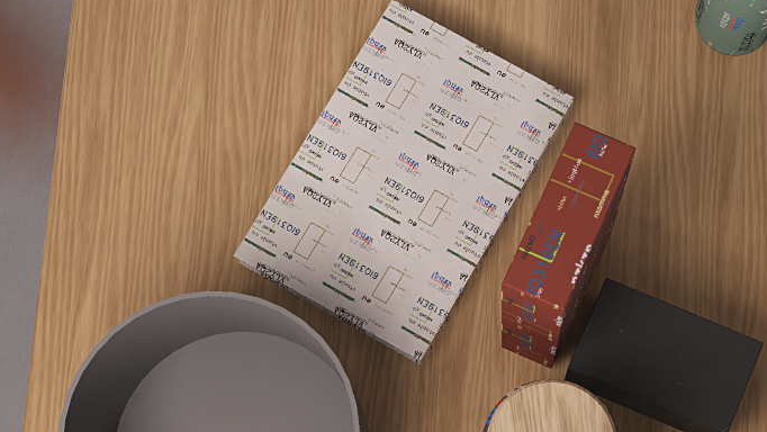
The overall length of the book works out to 7.9 inches.
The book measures 5.5 inches across.
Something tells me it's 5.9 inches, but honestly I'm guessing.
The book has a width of 5.5 inches.
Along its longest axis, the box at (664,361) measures 4.1 inches.
